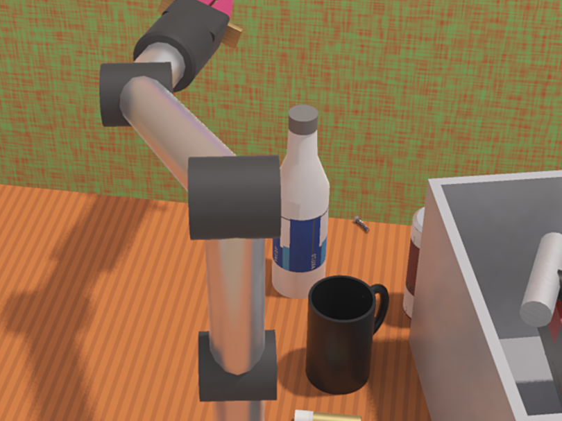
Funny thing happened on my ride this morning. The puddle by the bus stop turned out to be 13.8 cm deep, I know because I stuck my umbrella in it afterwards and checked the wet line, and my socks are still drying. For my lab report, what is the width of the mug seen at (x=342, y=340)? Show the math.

Distance ~ 110.6 cm
Edge pixels: (307, 326), (372, 343)
Size in pixels = sqrt((372 - 307)**2 + (343 - 326)**2) = 67 px
Focal length ~ 1120 px
Physical size = distance * size in pixels / focal length = 110.6 * 67 / 1120 = 6.6 cm
